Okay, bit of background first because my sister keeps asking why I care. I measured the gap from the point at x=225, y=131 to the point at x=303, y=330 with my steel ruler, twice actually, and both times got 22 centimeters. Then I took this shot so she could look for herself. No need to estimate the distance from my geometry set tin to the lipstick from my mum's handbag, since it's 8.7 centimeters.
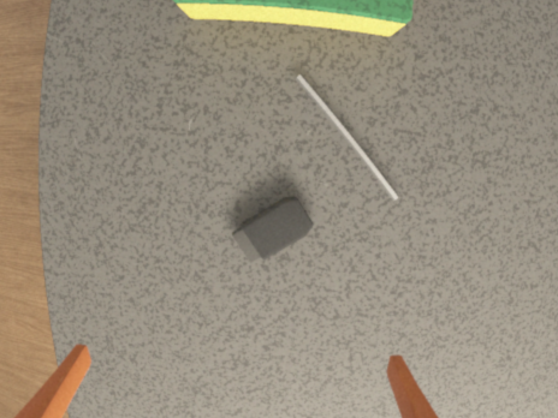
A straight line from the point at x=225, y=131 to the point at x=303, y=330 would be 22 centimeters long.
